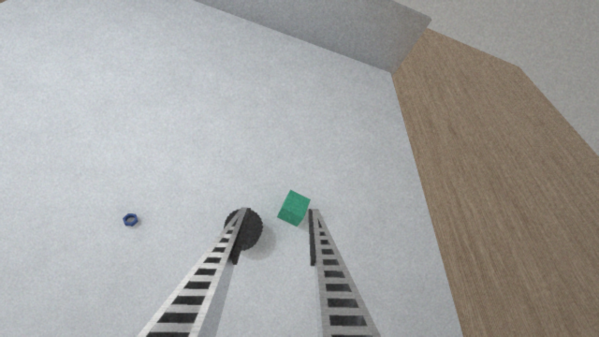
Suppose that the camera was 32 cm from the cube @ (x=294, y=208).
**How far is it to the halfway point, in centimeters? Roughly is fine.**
16 cm

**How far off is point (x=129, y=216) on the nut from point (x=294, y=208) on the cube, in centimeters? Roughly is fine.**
about 19 cm

